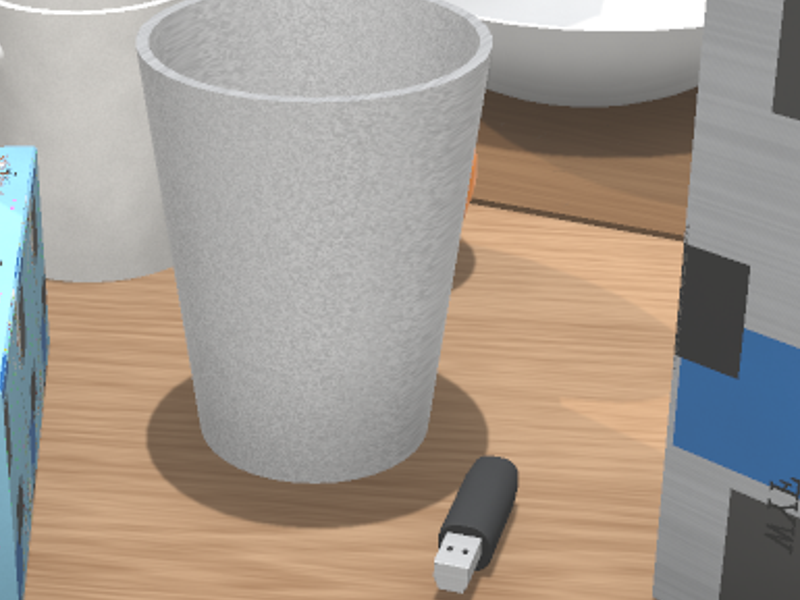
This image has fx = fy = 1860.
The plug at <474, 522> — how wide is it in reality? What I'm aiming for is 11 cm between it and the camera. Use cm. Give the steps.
Distance ≈ 42.2 cm
Edge pixels: (447, 513), (499, 535)
Apparent size = √((499 - 447)² + (535 - 513)²) = 56 px
True size = distance · apparent size / focal length = 42.2 · 56 / 1860 = 1.3 cm
